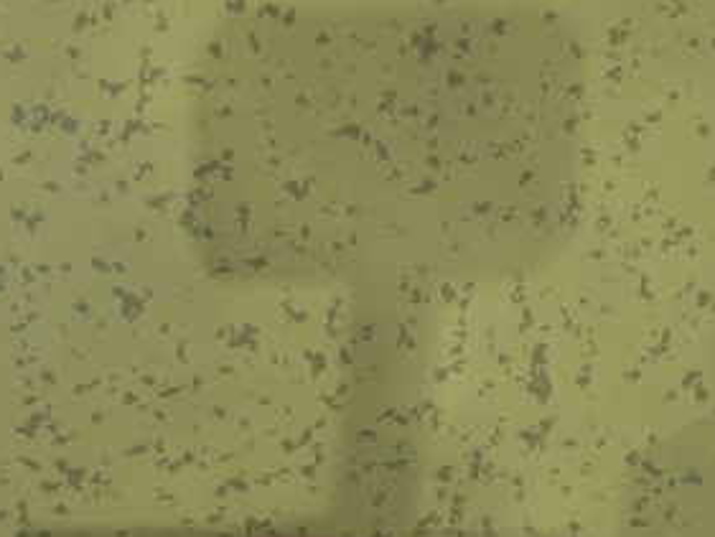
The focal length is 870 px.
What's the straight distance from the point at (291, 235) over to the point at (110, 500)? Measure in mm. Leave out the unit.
61
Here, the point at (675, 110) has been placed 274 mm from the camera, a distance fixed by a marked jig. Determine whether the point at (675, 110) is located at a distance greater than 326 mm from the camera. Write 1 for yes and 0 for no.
0
